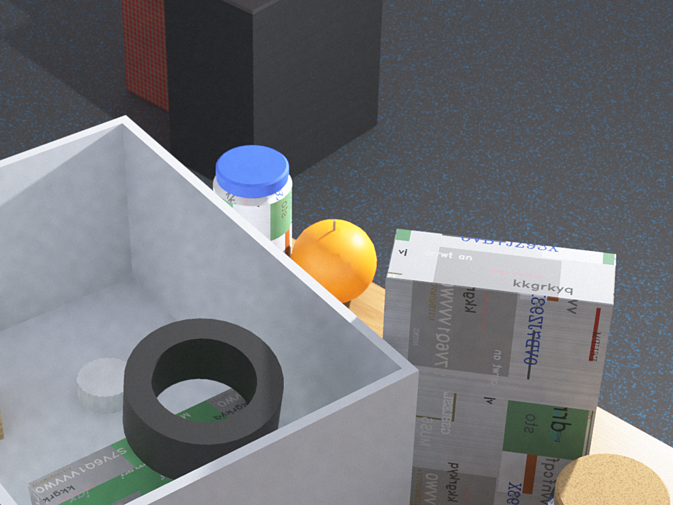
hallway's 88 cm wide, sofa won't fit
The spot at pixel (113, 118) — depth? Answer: 299.9 cm
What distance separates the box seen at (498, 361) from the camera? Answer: 120.8 cm
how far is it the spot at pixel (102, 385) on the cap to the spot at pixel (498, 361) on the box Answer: 35.5 cm
